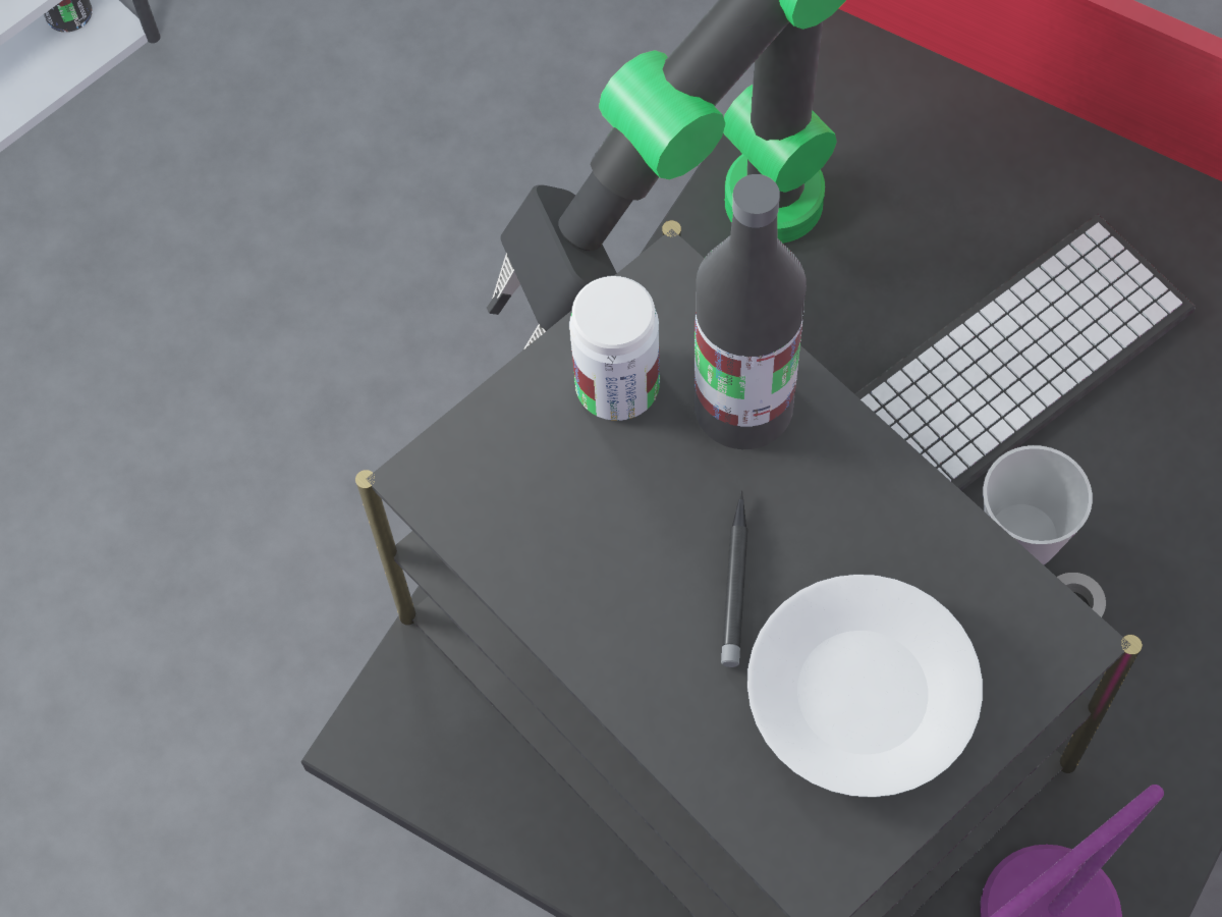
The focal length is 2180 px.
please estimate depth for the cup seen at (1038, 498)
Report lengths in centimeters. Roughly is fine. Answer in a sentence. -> I'd say 193cm.
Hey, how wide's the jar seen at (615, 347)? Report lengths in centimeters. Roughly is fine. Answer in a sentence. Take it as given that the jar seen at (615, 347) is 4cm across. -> The answer is 4cm.
